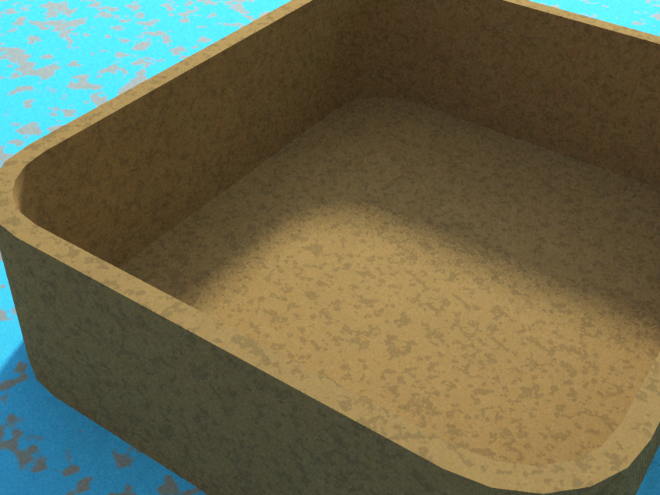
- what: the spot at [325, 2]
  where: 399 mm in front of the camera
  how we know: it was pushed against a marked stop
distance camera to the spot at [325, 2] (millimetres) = 399
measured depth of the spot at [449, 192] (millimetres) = 392
